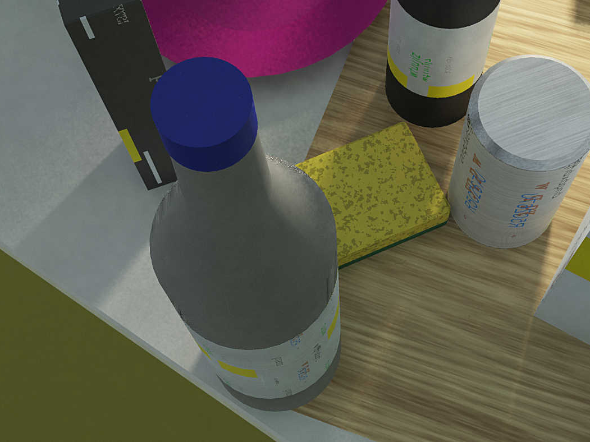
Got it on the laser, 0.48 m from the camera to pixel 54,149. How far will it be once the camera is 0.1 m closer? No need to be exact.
0.38 m
